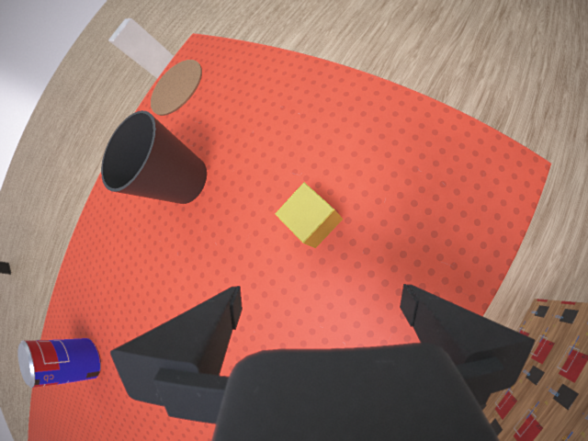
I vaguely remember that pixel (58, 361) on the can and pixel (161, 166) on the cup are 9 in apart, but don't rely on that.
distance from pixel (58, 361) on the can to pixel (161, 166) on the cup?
12.1 in.
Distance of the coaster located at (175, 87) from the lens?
15.1 in.
